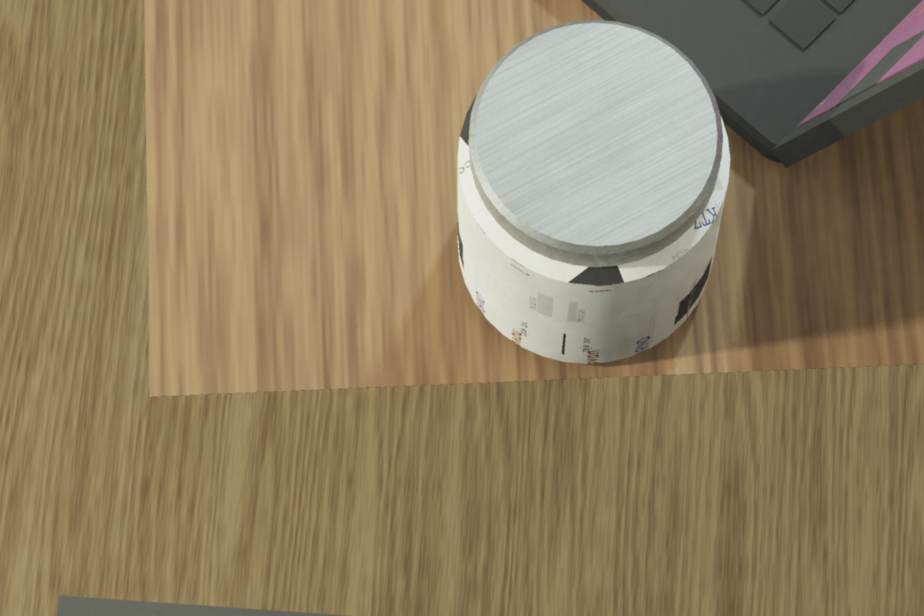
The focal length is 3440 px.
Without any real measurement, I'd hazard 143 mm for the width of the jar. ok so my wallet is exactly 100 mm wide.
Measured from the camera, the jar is 1065 mm away.
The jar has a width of 84 mm.
